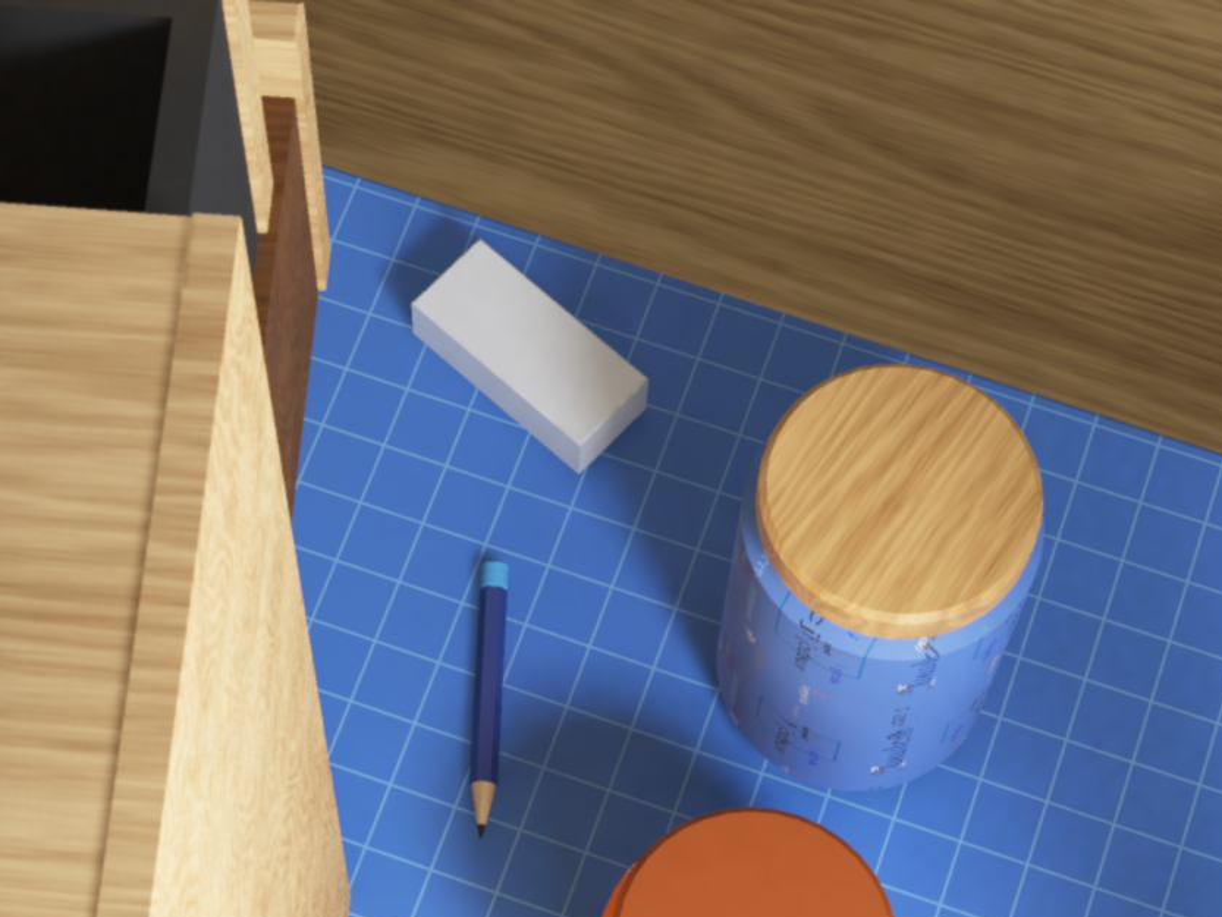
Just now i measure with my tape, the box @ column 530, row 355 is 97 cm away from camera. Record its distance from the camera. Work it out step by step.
Distance from the camera ~ 97.0 cm (given)
There's nothing to calculate: the depth is 97.0 cm.
